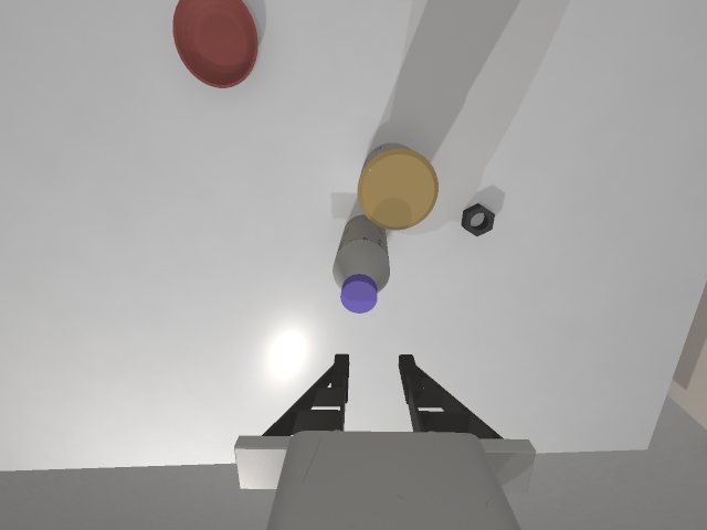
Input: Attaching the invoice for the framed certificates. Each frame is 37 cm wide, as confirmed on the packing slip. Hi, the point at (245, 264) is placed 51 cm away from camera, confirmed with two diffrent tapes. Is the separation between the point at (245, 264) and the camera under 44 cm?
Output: No
